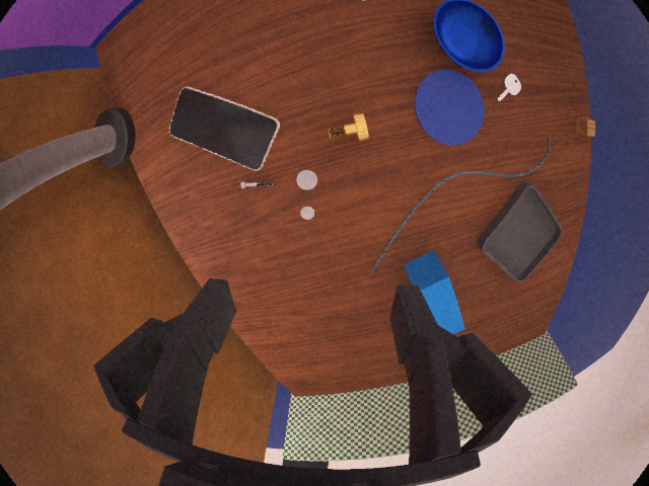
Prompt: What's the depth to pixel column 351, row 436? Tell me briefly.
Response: Pixel column 351, row 436 sits 44.7 centimetres from the camera.

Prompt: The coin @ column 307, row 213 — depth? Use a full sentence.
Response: The camera sees the coin @ column 307, row 213 at a depth of 30.8 centimetres.

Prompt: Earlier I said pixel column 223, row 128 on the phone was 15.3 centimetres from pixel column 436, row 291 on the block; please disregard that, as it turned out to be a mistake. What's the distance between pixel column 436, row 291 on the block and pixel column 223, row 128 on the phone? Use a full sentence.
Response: As the crow flies, pixel column 436, row 291 on the block to pixel column 223, row 128 on the phone is 33 centimetres.

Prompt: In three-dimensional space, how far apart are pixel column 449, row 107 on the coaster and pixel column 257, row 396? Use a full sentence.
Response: The Euclidean distance from pixel column 449, row 107 on the coaster to pixel column 257, row 396 measures 72.2 centimetres.

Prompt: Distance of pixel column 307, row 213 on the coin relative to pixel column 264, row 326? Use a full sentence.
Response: The distance from pixel column 307, row 213 on the coin to pixel column 264, row 326 is 24.7 centimetres.

